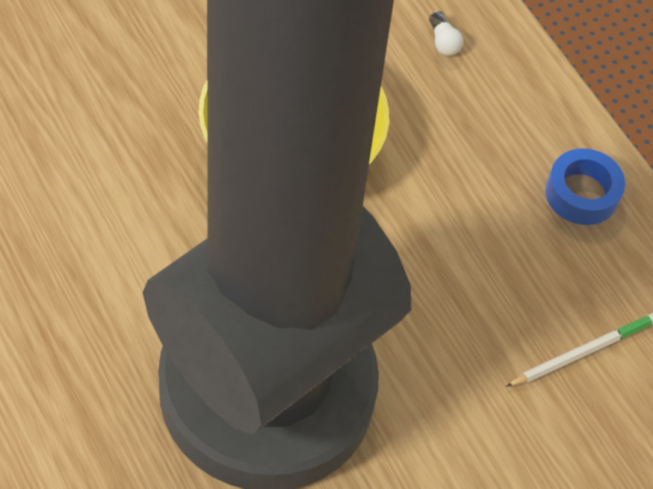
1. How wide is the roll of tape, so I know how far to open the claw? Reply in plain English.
The width of the roll of tape is 49 millimetres.
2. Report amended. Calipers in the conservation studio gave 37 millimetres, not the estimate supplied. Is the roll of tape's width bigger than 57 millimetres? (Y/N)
N
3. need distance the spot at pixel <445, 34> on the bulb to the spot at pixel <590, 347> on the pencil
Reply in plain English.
The spot at pixel <445, 34> on the bulb and the spot at pixel <590, 347> on the pencil are 192 millimetres apart.
